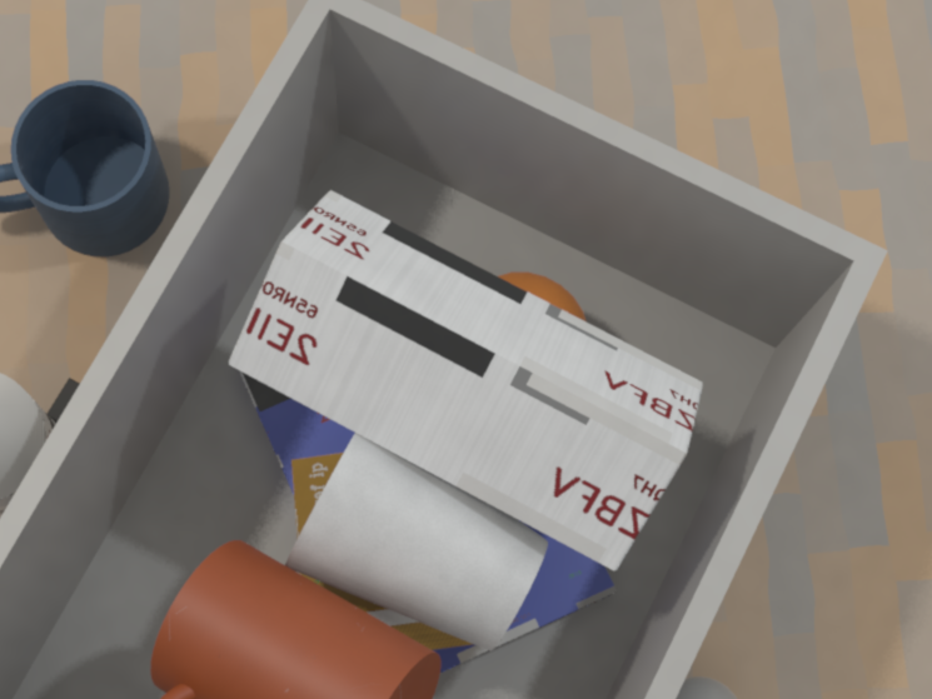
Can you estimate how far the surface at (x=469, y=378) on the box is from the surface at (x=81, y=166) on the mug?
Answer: 342 mm.
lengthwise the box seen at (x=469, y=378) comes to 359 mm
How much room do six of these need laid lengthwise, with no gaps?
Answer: 2154 mm.
